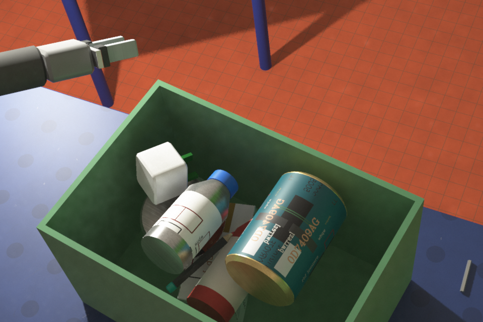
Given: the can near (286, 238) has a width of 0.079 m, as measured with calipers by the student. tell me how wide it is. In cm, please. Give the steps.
Actual span ≈ 7.9 cm (as stated)
Answer: 7.9 cm
